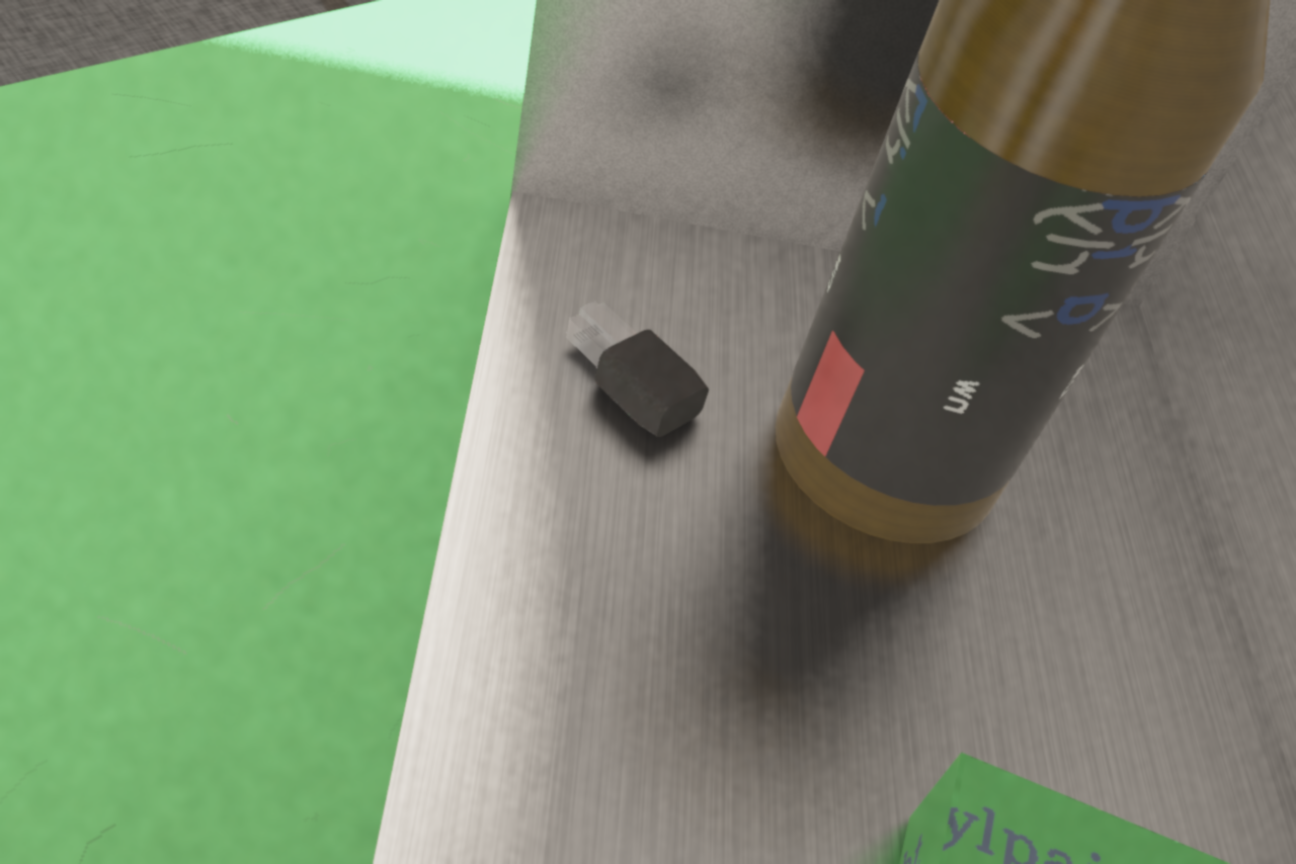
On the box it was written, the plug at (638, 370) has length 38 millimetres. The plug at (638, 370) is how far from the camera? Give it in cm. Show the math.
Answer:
Actual span = 3.8 cm (from the question)
Endpoints: (579, 313), (690, 420)
Span in pixels = √((690 − 579)² + (420 − 313)²) = 154 px
Focal length ≈ 1240 px
Depth = focal length × actual span / span in pixels = 1240 × 3.8 / 154 = 30.6 cm
